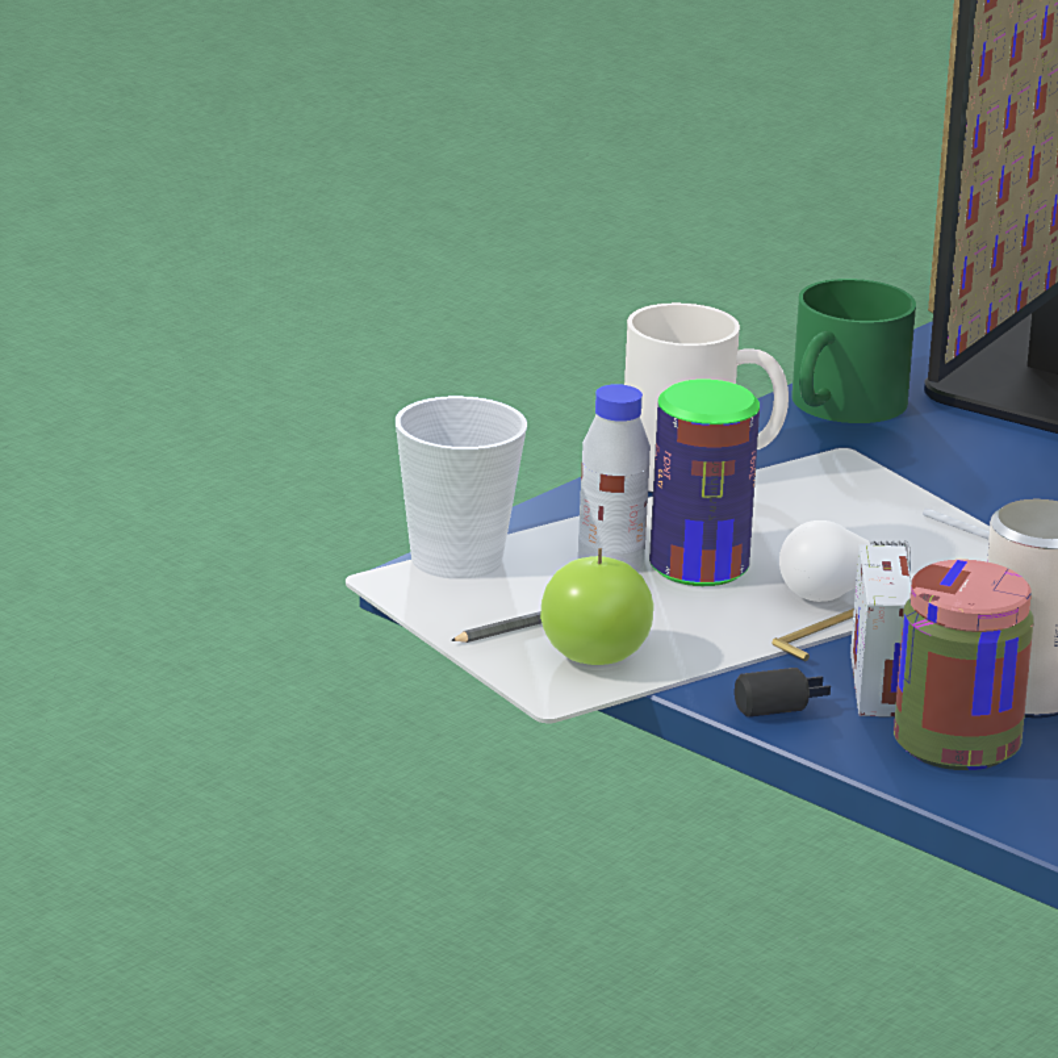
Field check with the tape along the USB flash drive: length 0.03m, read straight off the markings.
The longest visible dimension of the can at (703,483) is 0.13m.
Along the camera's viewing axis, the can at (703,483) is 2.48m out.
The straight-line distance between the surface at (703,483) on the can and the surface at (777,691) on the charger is 0.19m.
